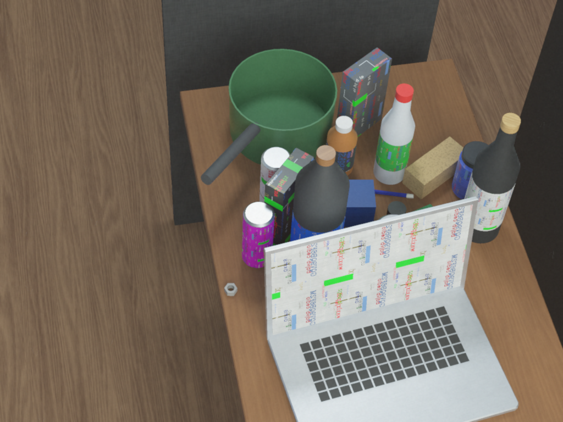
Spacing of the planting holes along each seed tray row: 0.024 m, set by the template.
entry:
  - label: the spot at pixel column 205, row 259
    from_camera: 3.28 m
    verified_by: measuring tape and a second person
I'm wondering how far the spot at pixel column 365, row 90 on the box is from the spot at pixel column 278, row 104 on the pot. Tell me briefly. 0.24 m
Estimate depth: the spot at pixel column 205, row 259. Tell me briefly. Depth: 3.28 m.
